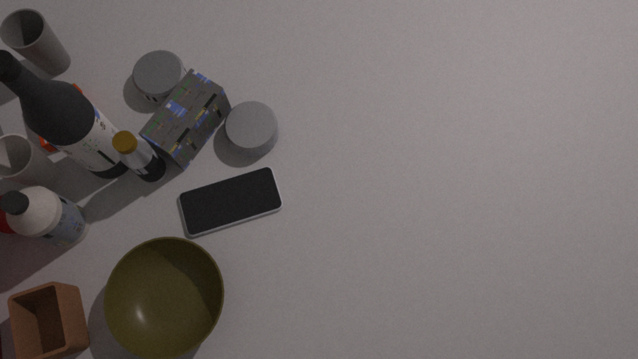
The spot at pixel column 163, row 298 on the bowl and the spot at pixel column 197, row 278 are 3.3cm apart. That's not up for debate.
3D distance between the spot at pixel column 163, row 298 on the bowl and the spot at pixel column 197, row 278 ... 3.3cm
